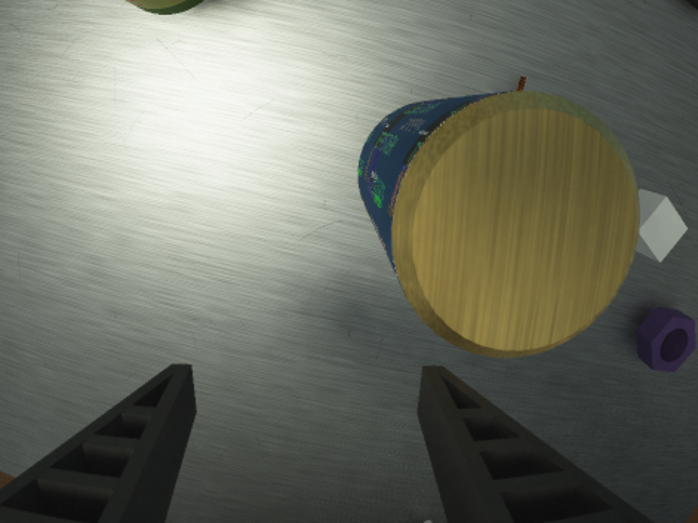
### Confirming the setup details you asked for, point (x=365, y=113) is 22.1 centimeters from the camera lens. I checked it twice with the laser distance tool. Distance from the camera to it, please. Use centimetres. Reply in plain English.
You said it's 22.1 centimeters.

